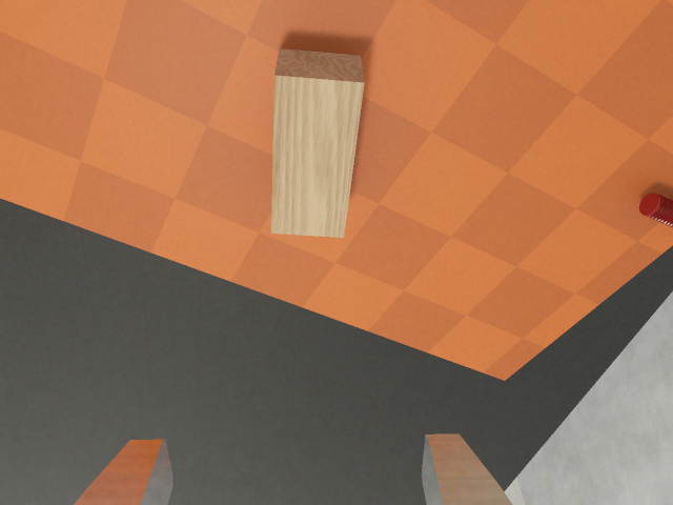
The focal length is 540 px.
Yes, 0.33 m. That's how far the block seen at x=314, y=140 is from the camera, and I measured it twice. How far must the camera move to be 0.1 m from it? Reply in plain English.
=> That comes to 0.23 m.
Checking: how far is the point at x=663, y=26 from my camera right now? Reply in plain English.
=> 0.329 m from the camera.
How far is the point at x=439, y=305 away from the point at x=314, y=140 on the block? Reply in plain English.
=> 0.222 m
